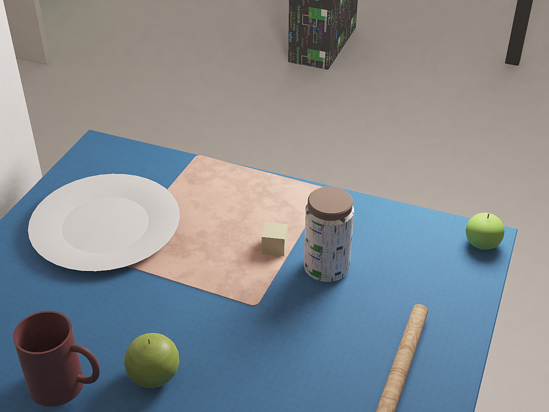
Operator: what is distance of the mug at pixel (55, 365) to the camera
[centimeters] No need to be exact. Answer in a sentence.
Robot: Along the camera's viewing axis, the mug at pixel (55, 365) is 112 cm out.
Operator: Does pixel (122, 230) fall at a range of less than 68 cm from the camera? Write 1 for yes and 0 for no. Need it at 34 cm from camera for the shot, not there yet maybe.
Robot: 0
